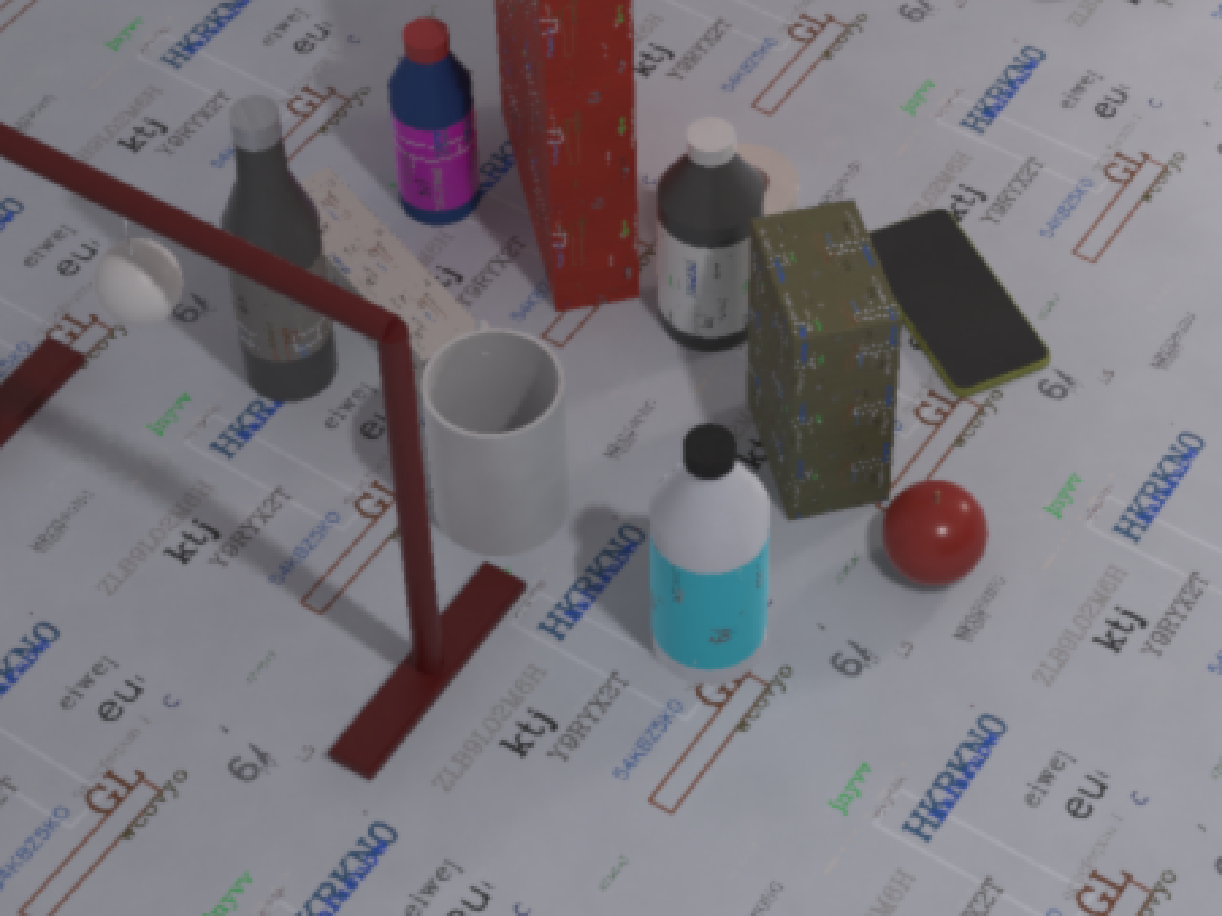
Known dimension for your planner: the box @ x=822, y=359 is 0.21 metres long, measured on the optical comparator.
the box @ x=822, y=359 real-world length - 0.21 metres
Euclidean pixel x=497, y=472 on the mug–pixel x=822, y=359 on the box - 0.22 metres
